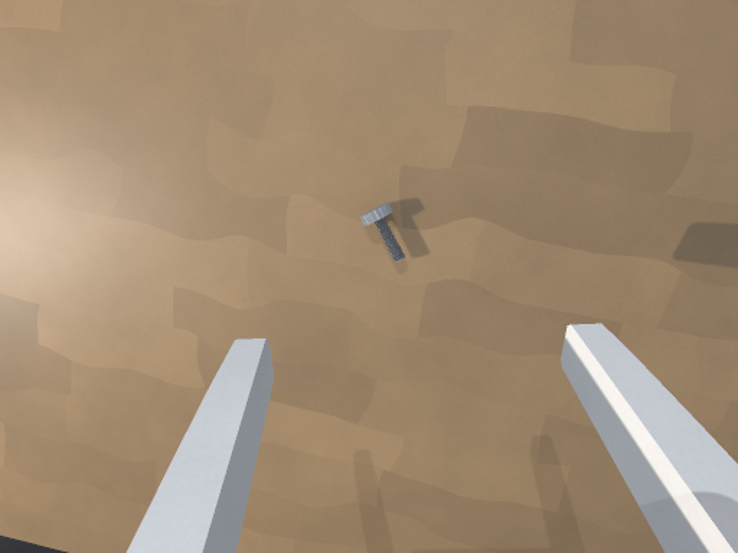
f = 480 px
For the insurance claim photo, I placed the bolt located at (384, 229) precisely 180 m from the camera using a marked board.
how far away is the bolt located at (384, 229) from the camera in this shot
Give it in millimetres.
It looks closer to 179mm, so I'd double-check that 180 m.
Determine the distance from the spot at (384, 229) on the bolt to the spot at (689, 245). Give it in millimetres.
112mm
